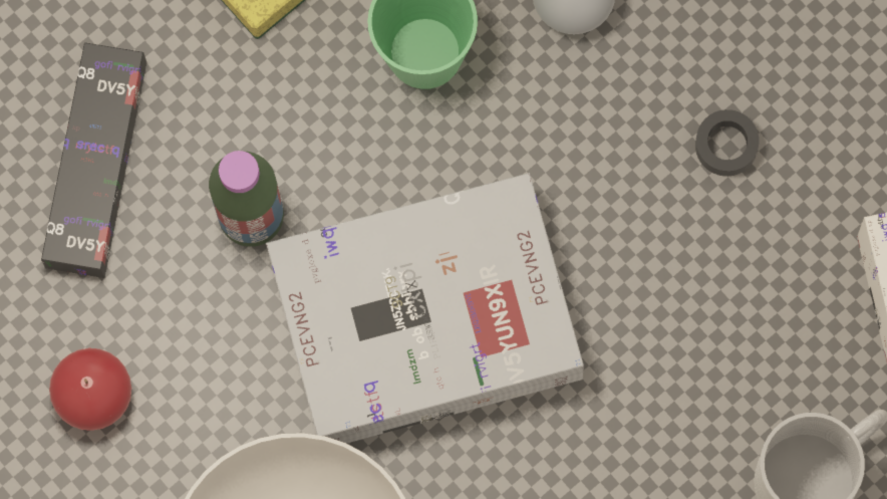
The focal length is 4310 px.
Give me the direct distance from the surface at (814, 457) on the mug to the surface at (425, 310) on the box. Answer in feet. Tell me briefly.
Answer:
roughly 1.1 ft
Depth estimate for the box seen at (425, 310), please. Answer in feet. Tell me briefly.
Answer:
Around 11 ft.
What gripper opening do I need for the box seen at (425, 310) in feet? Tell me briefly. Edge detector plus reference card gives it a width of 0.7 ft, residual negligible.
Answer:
0.7 ft
